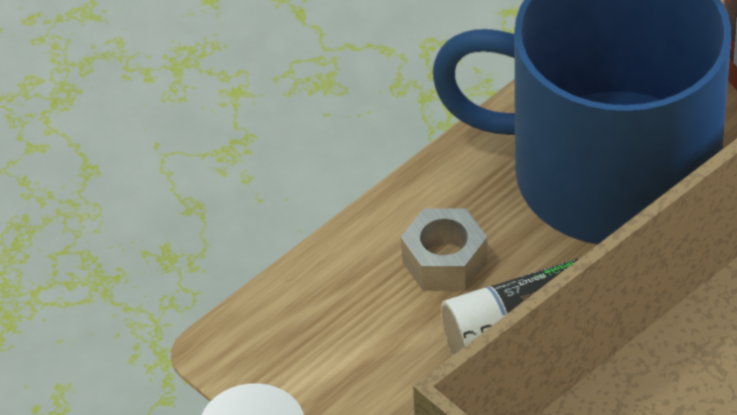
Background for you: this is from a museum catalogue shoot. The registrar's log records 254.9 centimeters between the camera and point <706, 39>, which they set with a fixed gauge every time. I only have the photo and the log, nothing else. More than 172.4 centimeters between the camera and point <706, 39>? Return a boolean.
true

